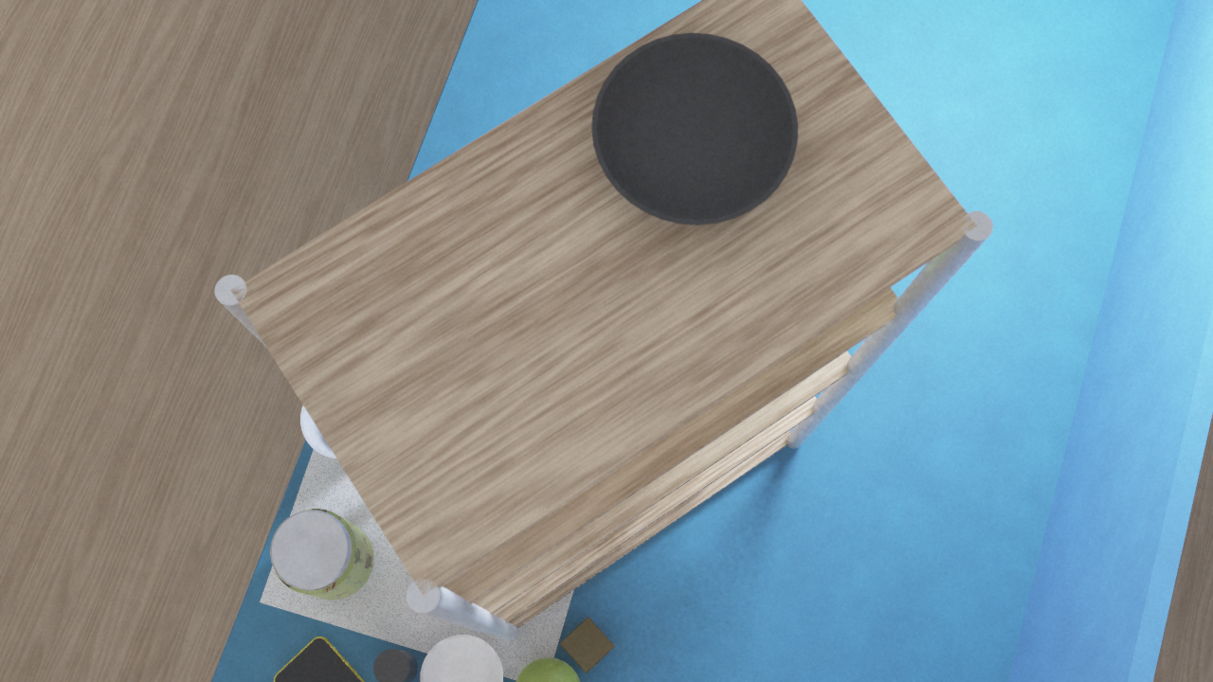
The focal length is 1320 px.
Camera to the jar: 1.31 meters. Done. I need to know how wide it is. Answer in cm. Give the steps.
Distance from the camera ≈ 131.0 cm (from the question)
Edges: (308, 594), (335, 513)
Apparent size = √((335 - 308)² + (594 - 513)²) = 85 px
Actual size = distance from the camera × apparent size / focal length = 131.0 × 85 / 1320 = 8.4 cm
